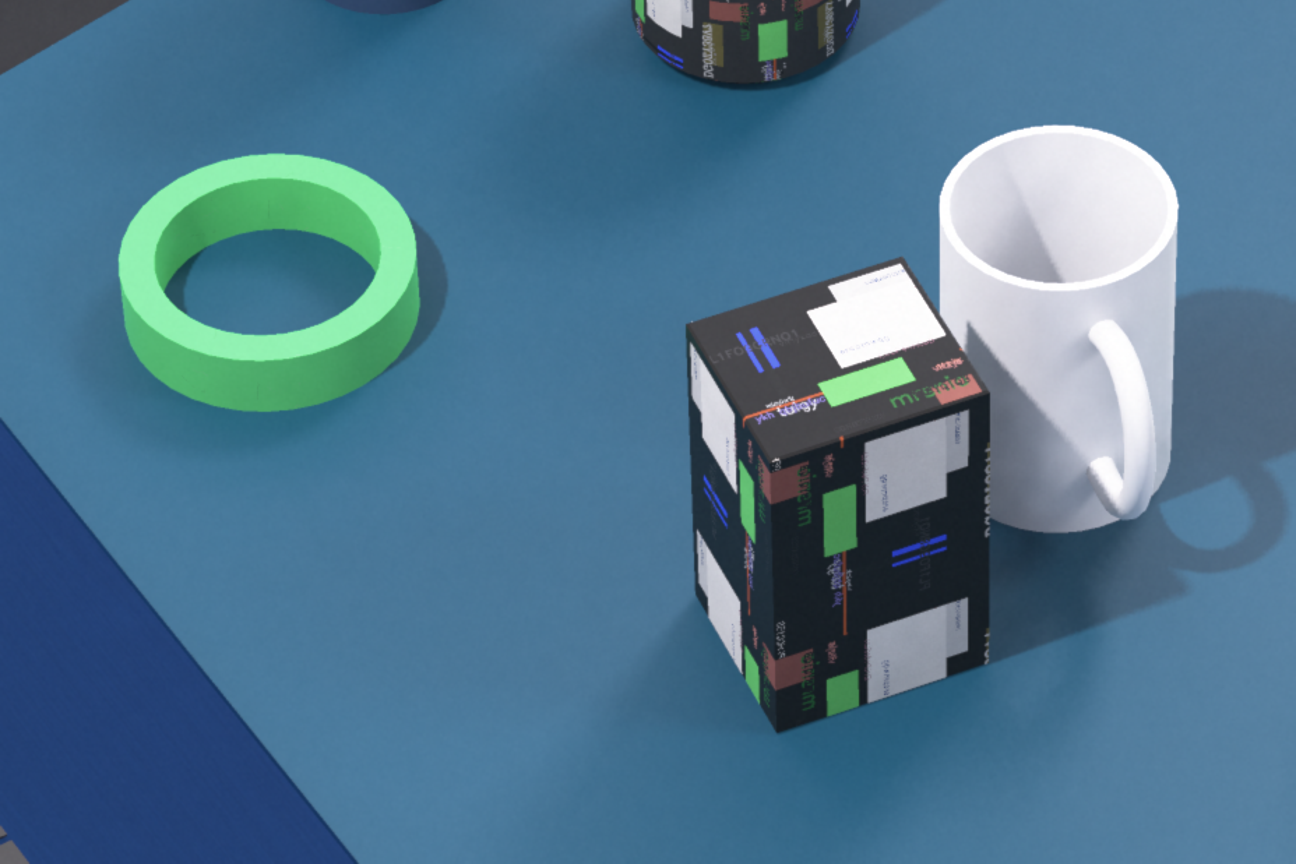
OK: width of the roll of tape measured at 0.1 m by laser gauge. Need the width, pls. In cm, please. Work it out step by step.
Actual size = 10.0 cm (as stated)
No estimate is needed, so the answer is 10.0 cm.
